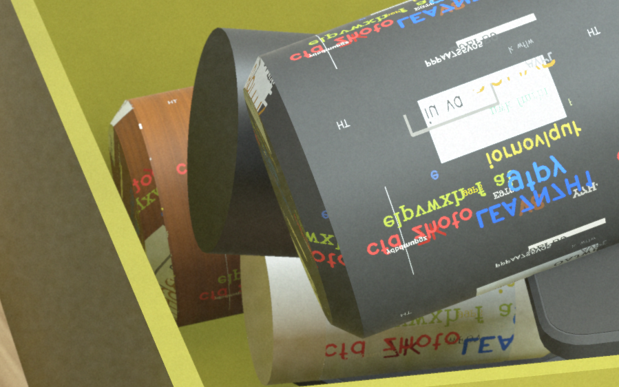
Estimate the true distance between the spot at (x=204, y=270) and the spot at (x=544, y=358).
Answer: 4 inches
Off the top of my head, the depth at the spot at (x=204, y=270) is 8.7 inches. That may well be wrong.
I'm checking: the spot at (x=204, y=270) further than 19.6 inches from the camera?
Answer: yes
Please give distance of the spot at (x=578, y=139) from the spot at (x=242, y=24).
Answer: 11.8 inches
